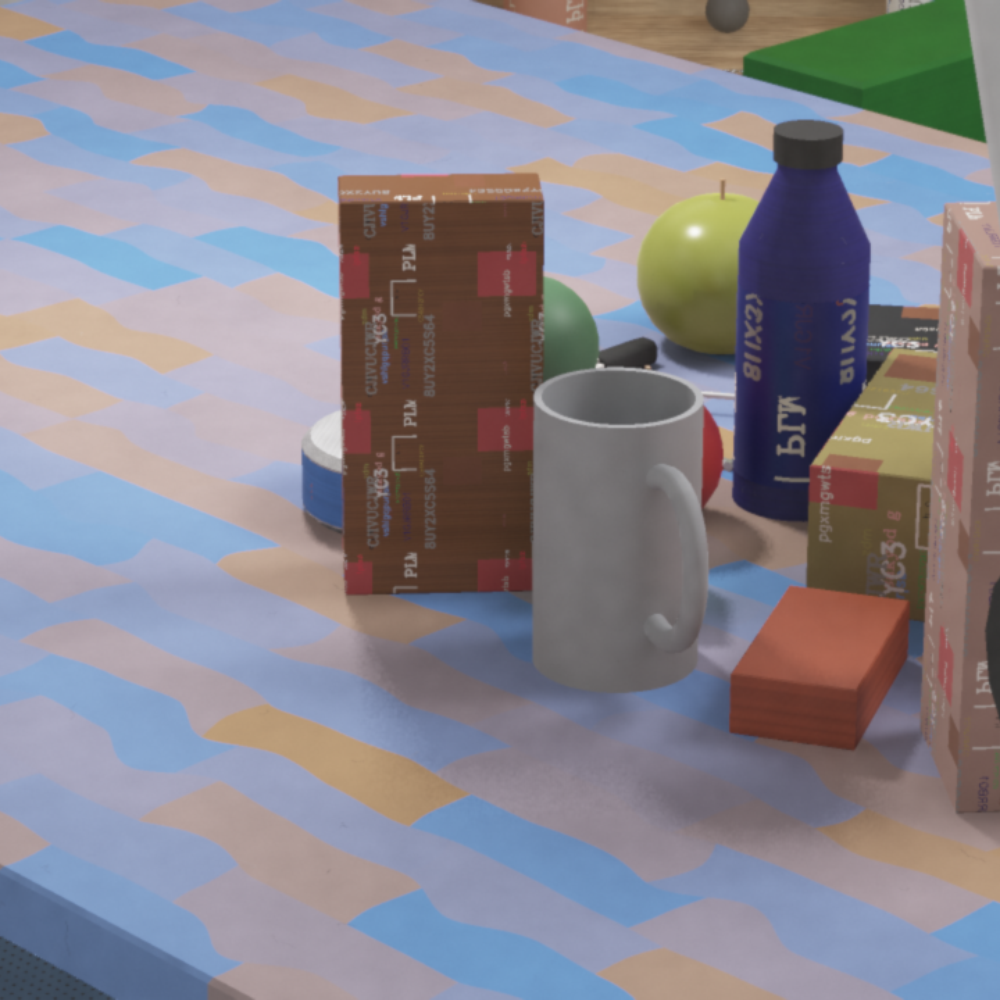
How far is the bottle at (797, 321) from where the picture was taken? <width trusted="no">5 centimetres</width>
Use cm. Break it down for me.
Real size ~ 5.6 cm
Edge pixels: (736, 318), (866, 322)
Apparent size = sqrt((866 - 736)**2 + (322 - 318)**2) = 130 px
Focal length ~ 4000 px
Distance from the camera = focal length * real size / apparent size = 4000 * 5.6 / 130 = 172.3 cm
